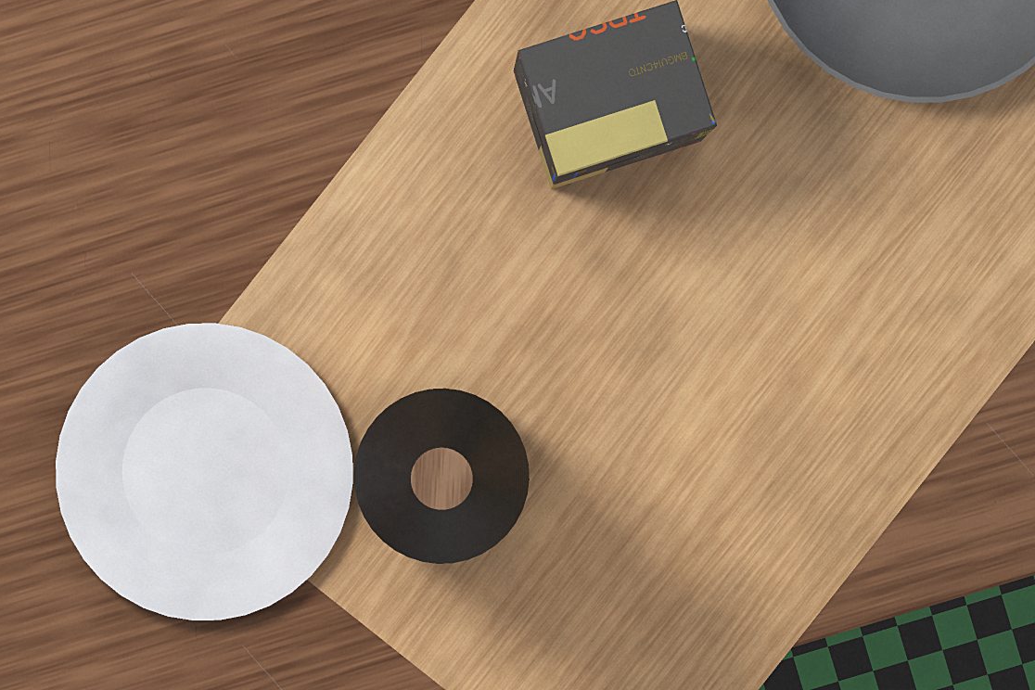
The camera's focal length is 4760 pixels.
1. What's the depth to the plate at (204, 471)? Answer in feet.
8.6 ft
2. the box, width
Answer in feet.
0.3 ft
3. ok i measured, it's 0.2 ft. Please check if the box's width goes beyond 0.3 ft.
no
